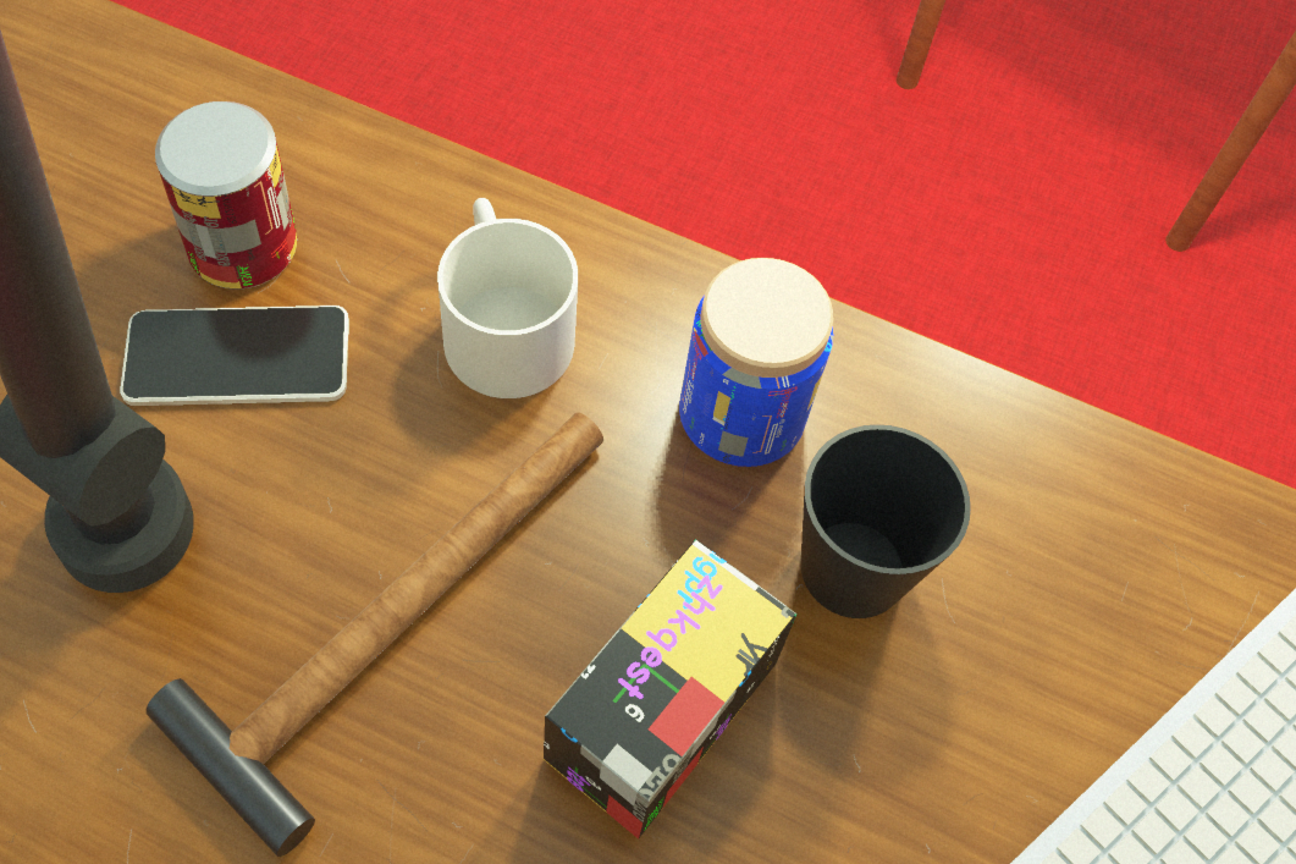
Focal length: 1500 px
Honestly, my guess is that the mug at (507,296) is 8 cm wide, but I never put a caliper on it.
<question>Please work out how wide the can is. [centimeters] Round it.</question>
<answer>7 cm</answer>
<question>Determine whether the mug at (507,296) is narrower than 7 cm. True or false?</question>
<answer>false</answer>
